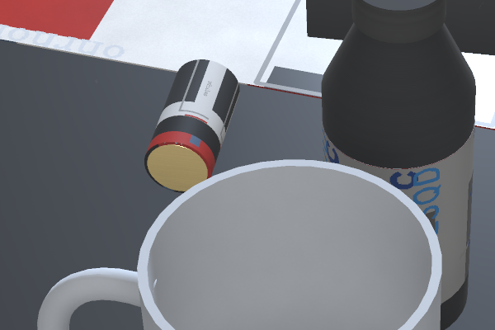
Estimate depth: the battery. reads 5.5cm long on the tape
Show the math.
Physical size ≈ 5.5 cm, as given
Edge pixels: (169, 190), (216, 62)
Size in pixels = √((216 − 169)² + (190 − 62)²) = 136 px
Focal length ≈ 1940 px
Distance = focal length × physical size / size in pixels = 1940 × 5.5 / 136 = 78.5 cm
